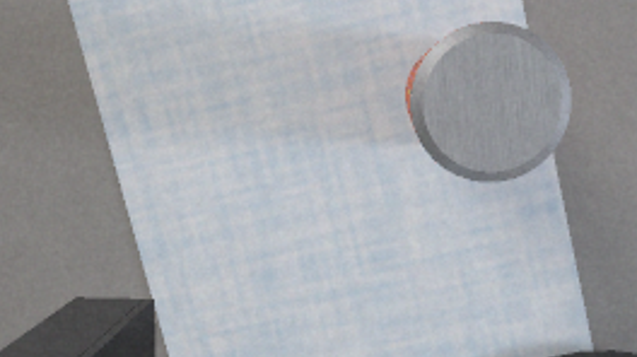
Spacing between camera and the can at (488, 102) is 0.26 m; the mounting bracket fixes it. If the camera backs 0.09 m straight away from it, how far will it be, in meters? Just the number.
0.35
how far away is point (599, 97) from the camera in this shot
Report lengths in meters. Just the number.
0.399
